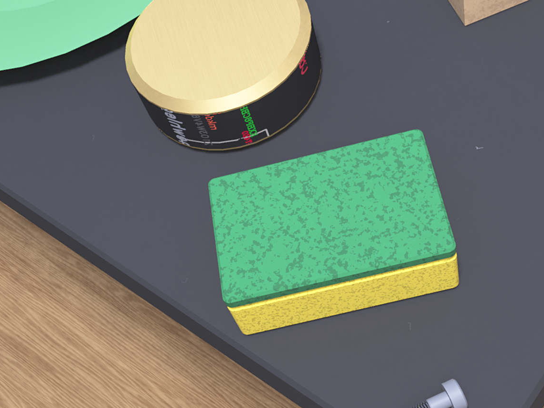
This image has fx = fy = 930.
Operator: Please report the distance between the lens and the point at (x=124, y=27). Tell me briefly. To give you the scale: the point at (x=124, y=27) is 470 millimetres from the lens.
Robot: It's 470 millimetres away.
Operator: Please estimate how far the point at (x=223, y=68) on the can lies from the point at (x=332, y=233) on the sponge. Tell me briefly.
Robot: It comes to 95 millimetres.
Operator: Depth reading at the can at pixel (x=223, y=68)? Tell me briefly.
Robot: 394 millimetres from the camera.
